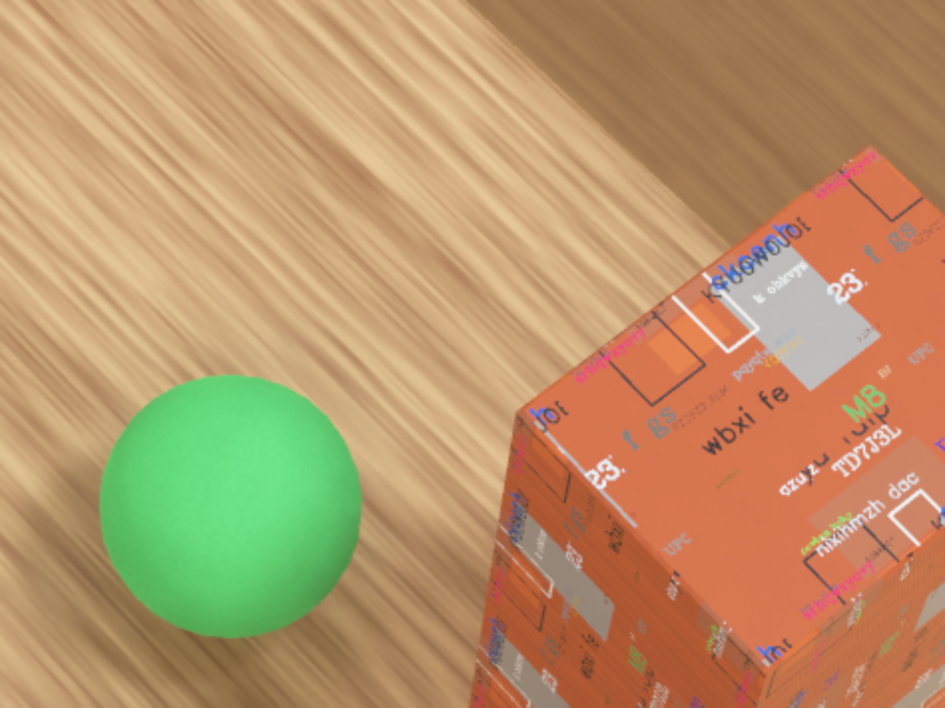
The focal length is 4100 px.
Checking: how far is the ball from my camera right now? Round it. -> 0.86 m
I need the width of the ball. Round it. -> 0.06 m
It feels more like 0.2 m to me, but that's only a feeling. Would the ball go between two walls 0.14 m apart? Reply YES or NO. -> YES
